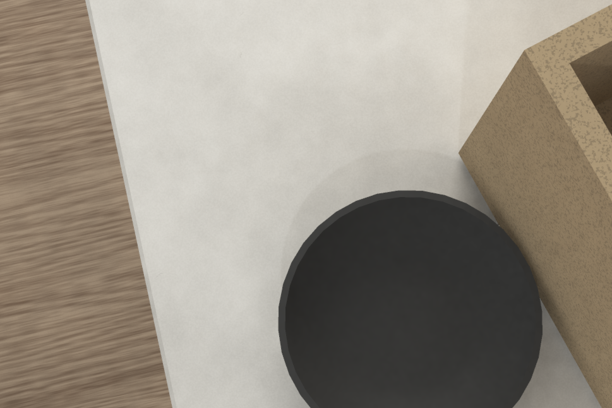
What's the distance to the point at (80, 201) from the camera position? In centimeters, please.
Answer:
approximately 124.6cm
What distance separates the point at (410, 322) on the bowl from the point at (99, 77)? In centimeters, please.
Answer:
approximately 75.9cm
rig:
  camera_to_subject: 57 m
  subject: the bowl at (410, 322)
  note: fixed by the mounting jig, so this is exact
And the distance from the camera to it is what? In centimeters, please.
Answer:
That 57 m doesn't fit this picture. I'd estimate 57cm.
